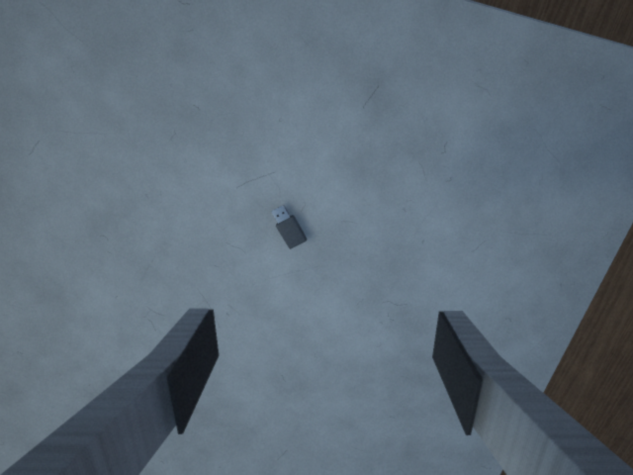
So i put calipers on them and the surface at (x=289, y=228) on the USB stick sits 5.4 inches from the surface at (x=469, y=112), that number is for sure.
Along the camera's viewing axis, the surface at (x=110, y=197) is 9 inches out.
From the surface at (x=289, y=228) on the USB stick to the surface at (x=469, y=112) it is 5.4 inches.
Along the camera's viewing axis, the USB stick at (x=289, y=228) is 8.9 inches out.
